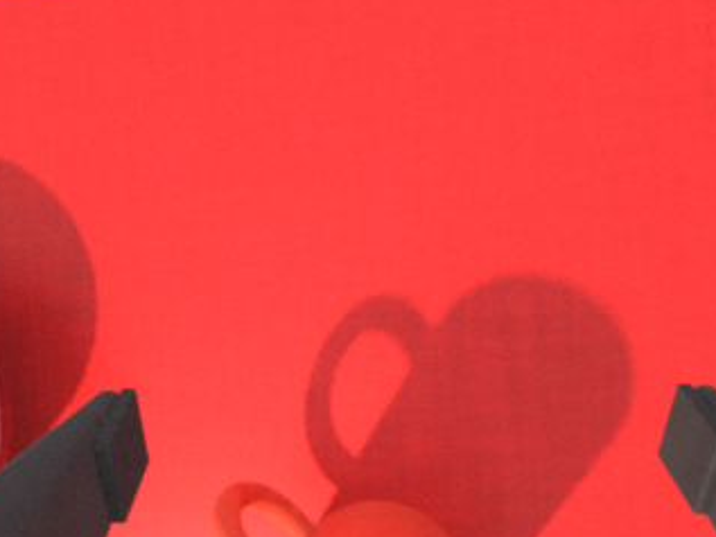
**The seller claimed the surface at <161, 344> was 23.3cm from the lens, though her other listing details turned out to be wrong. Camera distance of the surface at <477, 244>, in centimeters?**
About 26.7cm.

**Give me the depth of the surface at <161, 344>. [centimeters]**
About 28.9cm.

